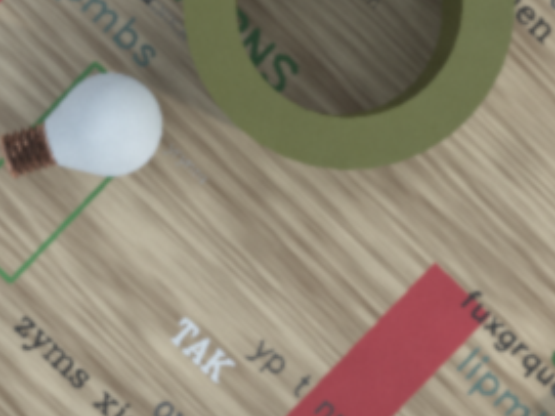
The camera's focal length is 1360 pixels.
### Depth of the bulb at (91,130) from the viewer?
Maybe 18.3 in.

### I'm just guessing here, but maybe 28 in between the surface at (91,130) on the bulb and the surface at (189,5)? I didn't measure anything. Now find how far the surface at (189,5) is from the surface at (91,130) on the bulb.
Around 2.2 in.

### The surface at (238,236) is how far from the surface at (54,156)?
About 3 in apart.

